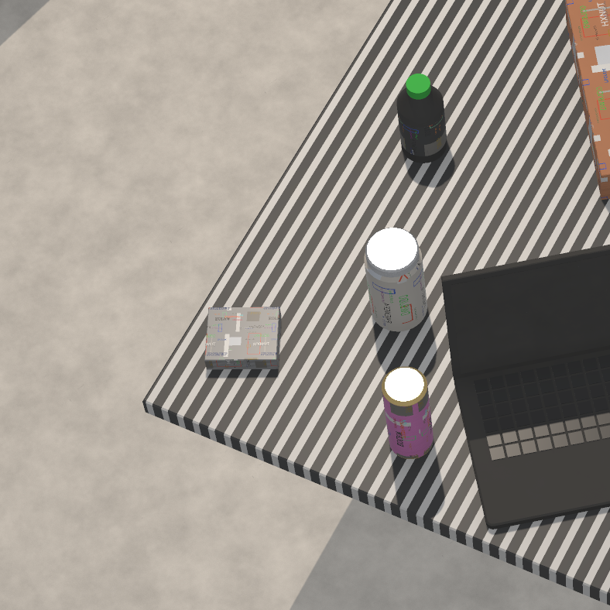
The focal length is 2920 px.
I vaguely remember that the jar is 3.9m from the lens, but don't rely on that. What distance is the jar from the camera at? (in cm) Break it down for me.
True size ≈ 6.8 cm
Edge pixels: (367, 283), (423, 275)
Size in pixels = √((423 − 367)² + (283 − 275)²) = 57 px
Depth = focal length × true size / size in pixels = 2920 × 6.8 / 57 = 348.4 cm
